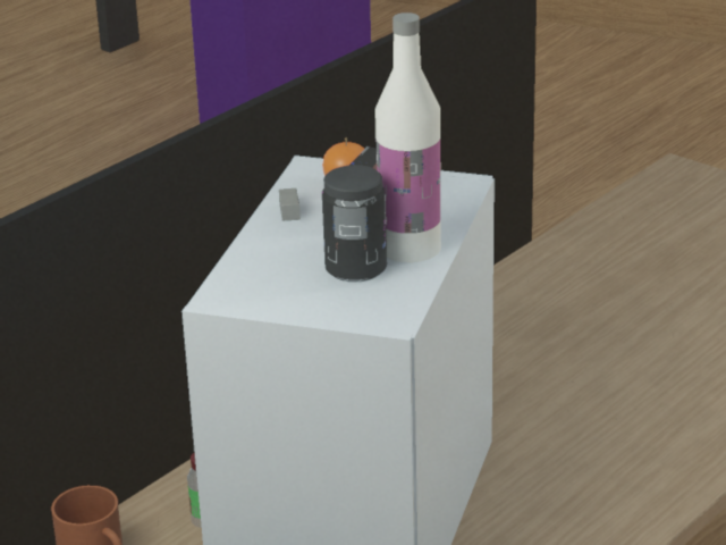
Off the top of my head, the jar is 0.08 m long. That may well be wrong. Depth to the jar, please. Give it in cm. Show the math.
True size ≈ 13.8 cm
Edges: (352, 165), (356, 281)
Size in the image = √((356 - 352)² + (281 - 165)²) = 116 px
Focal length ≈ 1820 px
Depth = focal length · true size / size in the image = 1820 · 13.8 / 116 = 216.5 cm
